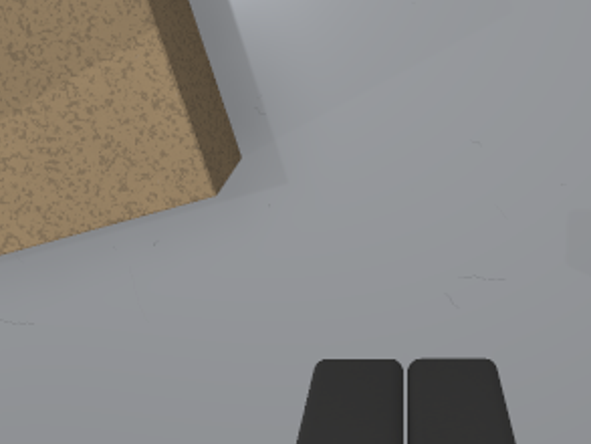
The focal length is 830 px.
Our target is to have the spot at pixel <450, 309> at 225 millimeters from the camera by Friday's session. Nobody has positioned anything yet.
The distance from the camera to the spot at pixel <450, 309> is 357 millimeters.
